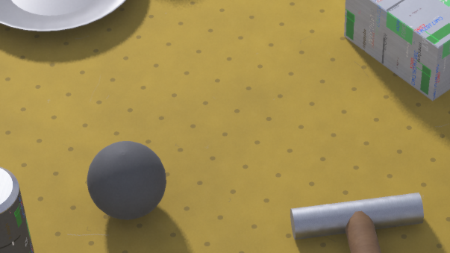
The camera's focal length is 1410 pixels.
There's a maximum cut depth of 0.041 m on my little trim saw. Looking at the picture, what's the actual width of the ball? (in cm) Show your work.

Distance ≈ 117.8 cm
Endpoints: (87, 180), (166, 180)
Apparent span = 166 − 87 = 79 px
True span = distance × apparent span ÷ focal length = 117.8 × 79 ÷ 1410 = 6.6 cm
